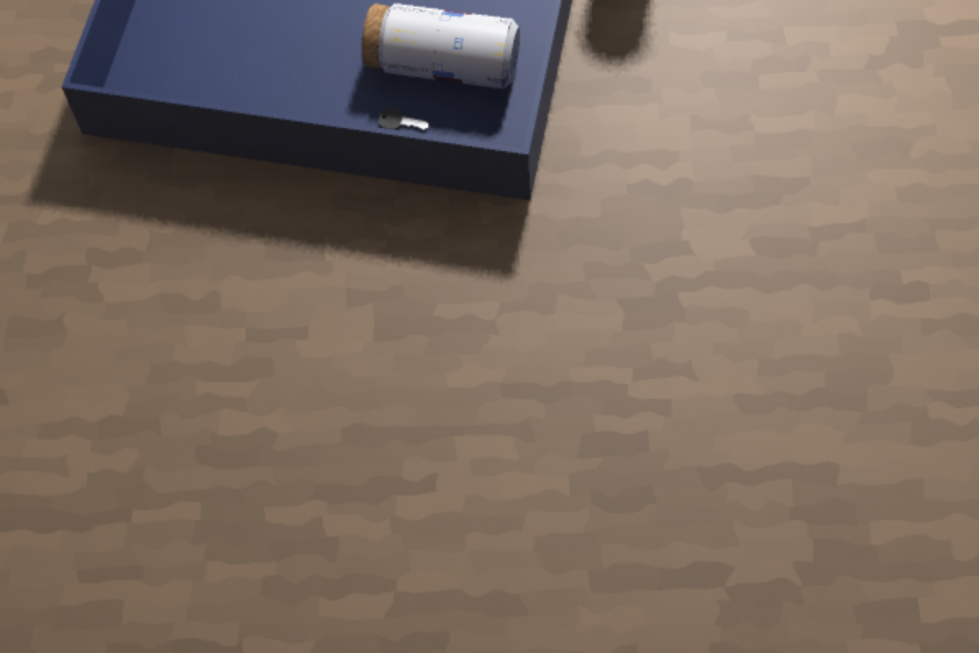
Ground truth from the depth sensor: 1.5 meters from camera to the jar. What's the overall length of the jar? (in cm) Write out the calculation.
Distance ~ 150.0 cm, as given
Endpoints: (362, 34), (517, 55)
Size in pixels = sqrt((517 - 362)**2 + (55 - 34)**2) = 156 px
Focal length ~ 1790 px
Physical size = distance * size in pixels / focal length = 150.0 * 156 / 1790 = 13.1 cm
